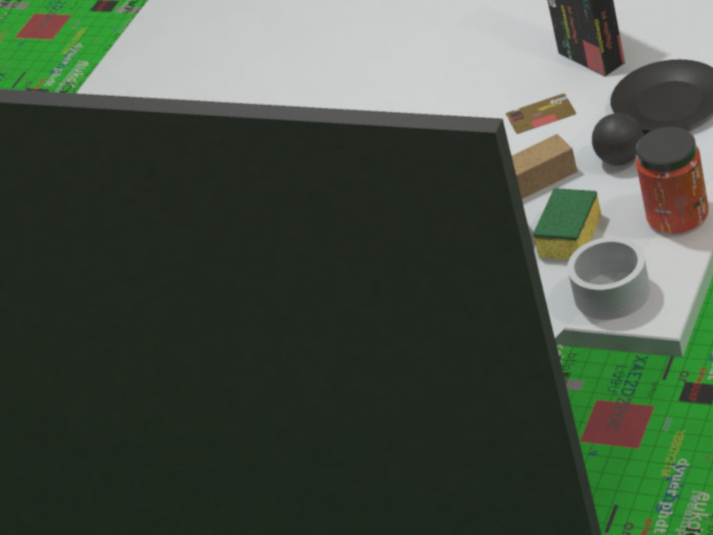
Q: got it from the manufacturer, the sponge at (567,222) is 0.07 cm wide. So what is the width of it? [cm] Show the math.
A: 0.07 cm can't be right, so I'll go by the picture.
Depth ≈ 245.9 cm
Opposite edges: (543, 213), (592, 234)
Size in pixels = √((592 - 543)² + (234 - 213)²) = 53 px
Focal length ≈ 2010 px
Real size = depth · size in pixels / focal length = 245.9 · 53 / 2010 = 6.5 cm
